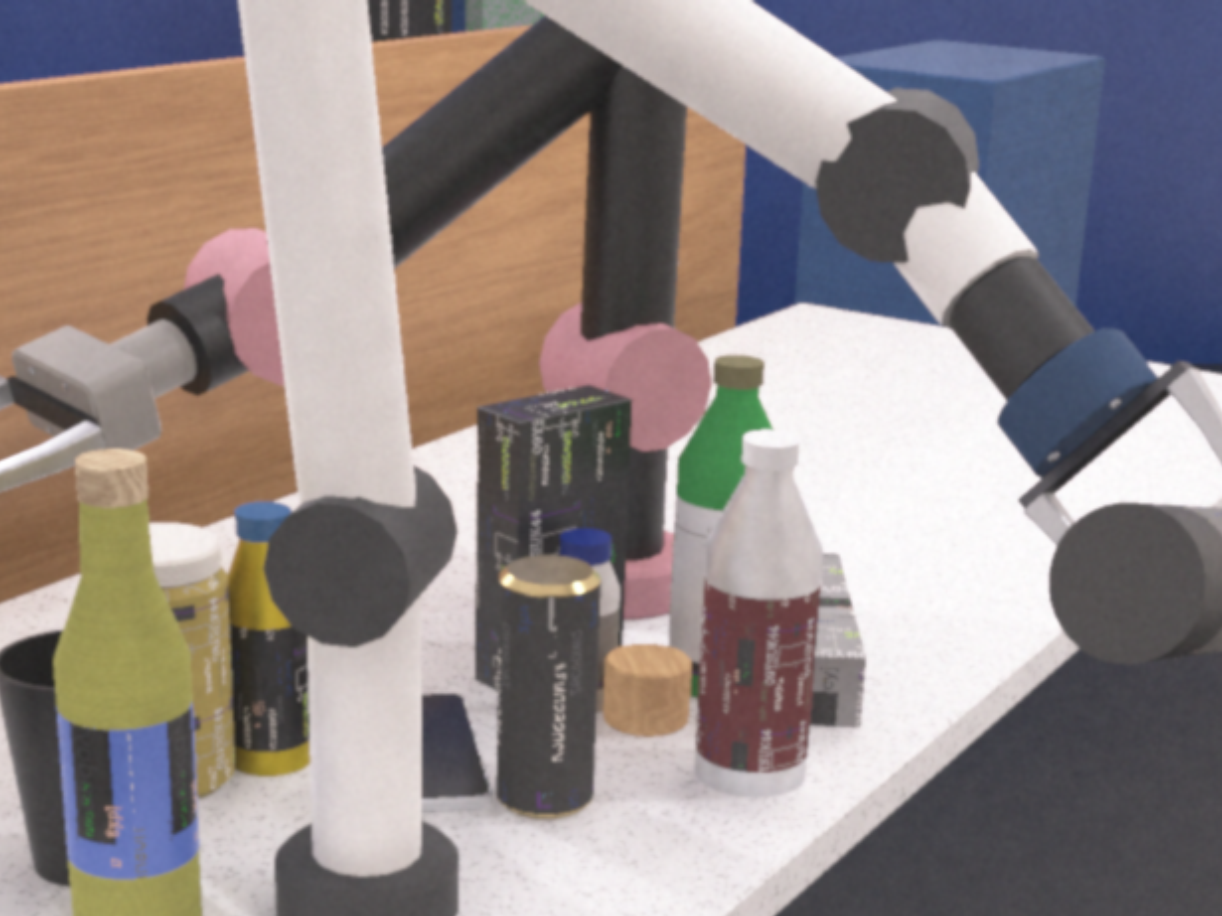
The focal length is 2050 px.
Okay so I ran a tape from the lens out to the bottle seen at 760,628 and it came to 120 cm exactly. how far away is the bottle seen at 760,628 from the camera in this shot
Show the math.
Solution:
Distance = 120.0 cm (your figure)
Answer: 120.0 cm
